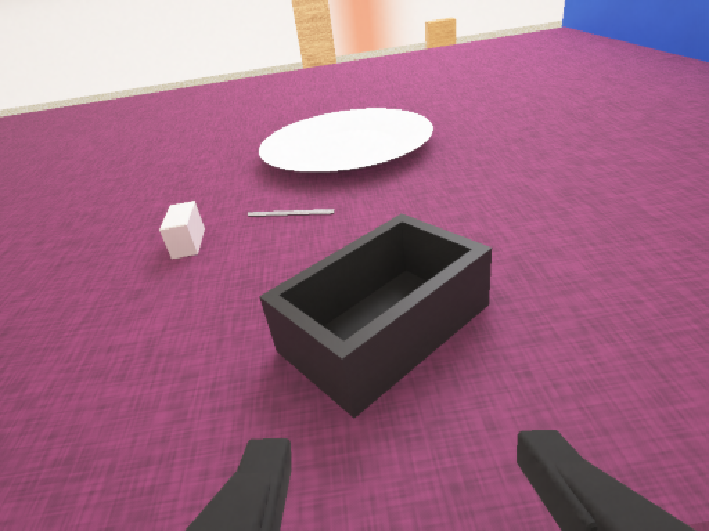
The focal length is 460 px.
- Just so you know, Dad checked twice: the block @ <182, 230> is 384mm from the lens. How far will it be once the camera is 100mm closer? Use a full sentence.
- That comes to 284mm.
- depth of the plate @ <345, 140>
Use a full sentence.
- The depth of the plate @ <345, 140> is 581mm.
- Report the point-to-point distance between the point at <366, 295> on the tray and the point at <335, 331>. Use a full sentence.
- The distance from the point at <366, 295> on the tray to the point at <335, 331> is 38mm.
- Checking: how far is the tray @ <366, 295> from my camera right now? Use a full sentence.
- The camera sees the tray @ <366, 295> at a depth of 315mm.
